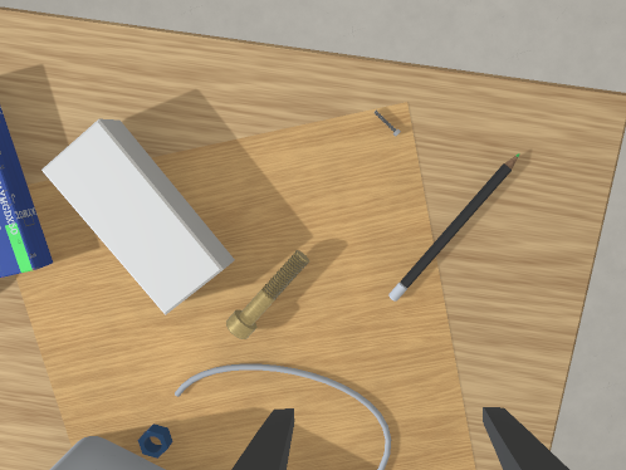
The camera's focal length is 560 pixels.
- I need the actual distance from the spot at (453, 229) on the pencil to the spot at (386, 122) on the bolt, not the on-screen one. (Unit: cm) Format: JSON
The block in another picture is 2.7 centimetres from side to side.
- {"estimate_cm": 8}
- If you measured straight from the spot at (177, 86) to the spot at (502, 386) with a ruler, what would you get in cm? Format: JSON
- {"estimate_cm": 29.5}
